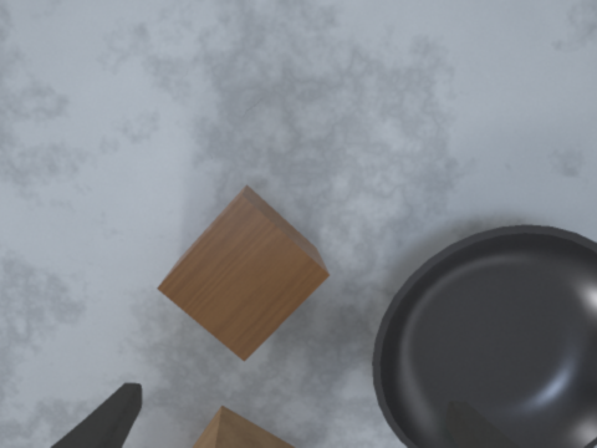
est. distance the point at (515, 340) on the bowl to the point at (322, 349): 7.9 centimeters
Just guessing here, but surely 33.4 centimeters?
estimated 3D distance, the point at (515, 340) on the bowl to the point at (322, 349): 7.9 centimeters
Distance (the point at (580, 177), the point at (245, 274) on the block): 13.6 centimeters
